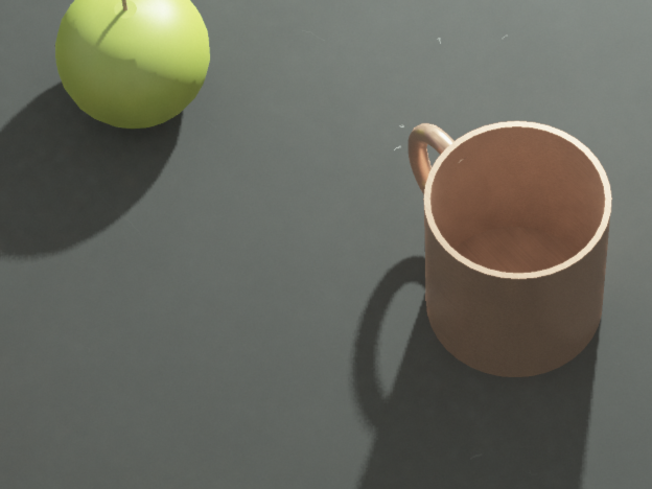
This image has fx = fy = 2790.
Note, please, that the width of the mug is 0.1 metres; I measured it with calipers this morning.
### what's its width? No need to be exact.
0.1 metres

